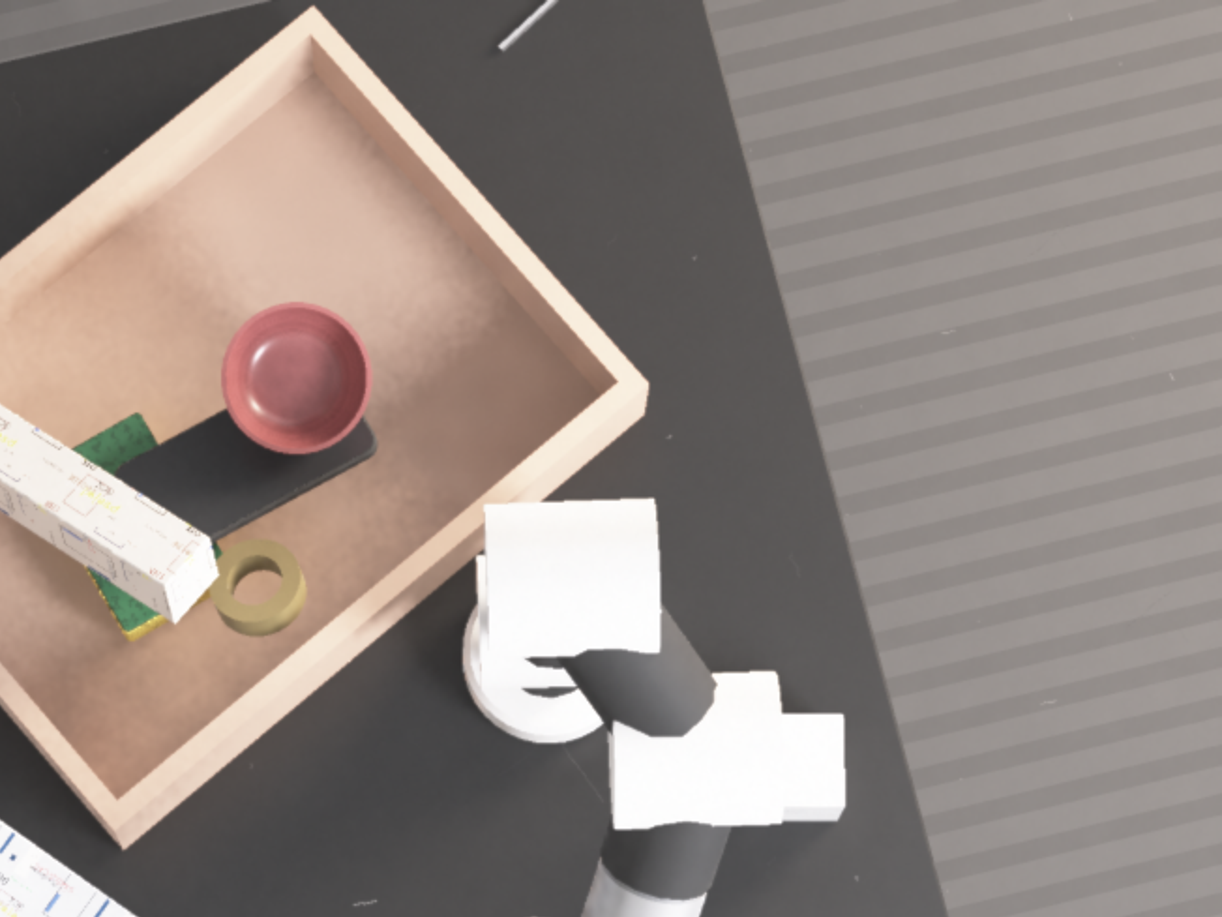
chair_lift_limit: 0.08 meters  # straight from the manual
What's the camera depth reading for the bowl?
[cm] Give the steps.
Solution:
True size ≈ 8.5 cm
Edge pixels: (222, 377), (370, 377)
Size in pixels = 370 − 222 = 148 px
Focal length ≈ 4720 px
Depth = focal length × true size / size in pixels = 4720 × 8.5 / 148 = 271.1 cm
